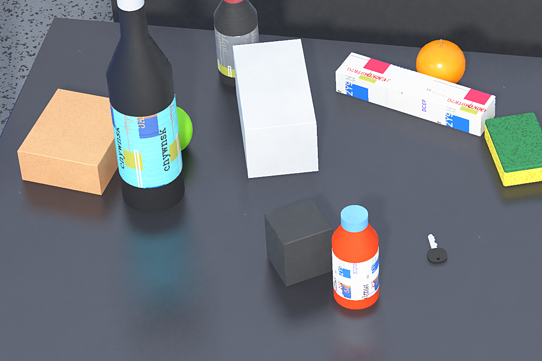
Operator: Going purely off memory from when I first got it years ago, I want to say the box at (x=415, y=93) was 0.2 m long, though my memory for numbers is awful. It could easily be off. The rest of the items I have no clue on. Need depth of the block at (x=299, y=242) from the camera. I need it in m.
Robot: 2.17
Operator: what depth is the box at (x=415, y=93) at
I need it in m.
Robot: 2.41
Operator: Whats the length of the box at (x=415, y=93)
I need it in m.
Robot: 0.21
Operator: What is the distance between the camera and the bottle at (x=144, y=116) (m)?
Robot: 2.21
